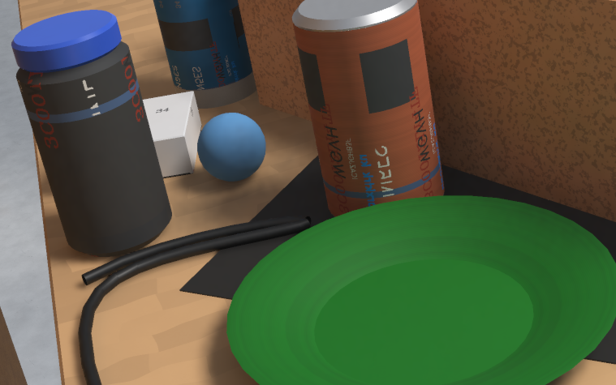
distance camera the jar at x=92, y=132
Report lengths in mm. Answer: 581 mm
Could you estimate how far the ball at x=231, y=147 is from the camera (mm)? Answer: 655 mm
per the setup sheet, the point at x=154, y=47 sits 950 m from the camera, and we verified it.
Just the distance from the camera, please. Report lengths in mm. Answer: 950 m can't be right. It looks like about 946 mm.
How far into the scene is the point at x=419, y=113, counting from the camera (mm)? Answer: 570 mm
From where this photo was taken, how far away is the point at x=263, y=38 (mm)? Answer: 744 mm
